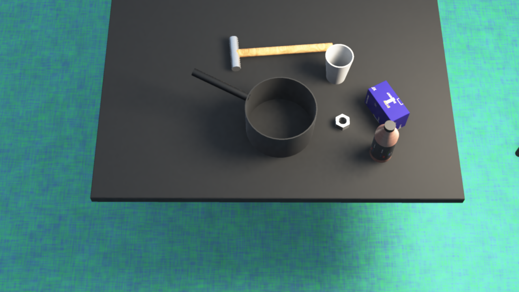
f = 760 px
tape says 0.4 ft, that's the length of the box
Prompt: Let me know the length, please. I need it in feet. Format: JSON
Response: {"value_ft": 0.4}

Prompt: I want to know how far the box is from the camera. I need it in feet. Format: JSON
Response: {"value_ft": 6.1}

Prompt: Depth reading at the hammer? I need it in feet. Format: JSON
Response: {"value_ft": 6.5}

